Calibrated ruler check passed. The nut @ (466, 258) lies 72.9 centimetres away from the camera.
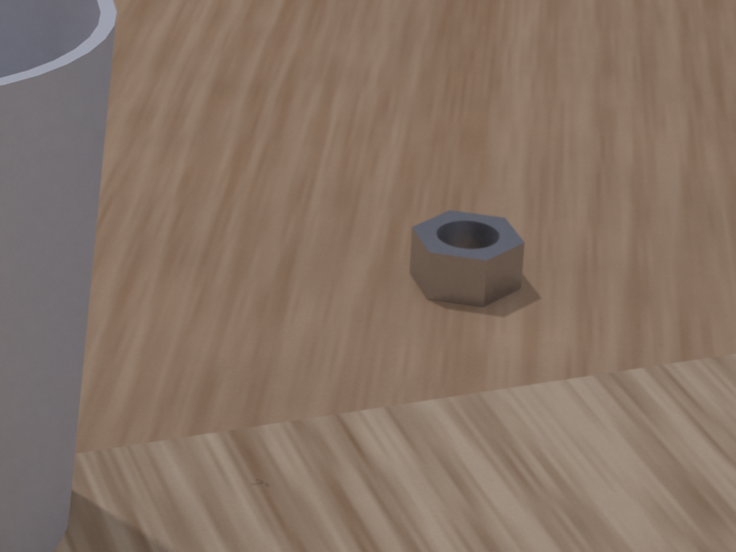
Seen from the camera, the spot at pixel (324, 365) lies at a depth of 69.7 centimetres.
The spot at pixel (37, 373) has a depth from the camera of 55.5 centimetres.
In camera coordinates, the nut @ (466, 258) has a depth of 72.9 centimetres.
